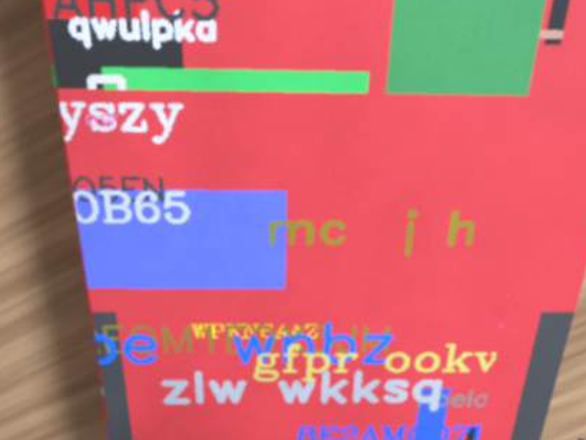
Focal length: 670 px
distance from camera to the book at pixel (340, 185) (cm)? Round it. 16 centimeters
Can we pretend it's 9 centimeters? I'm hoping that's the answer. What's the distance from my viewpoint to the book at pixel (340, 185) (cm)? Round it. 16 centimeters
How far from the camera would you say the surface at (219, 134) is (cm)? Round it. 16 centimeters
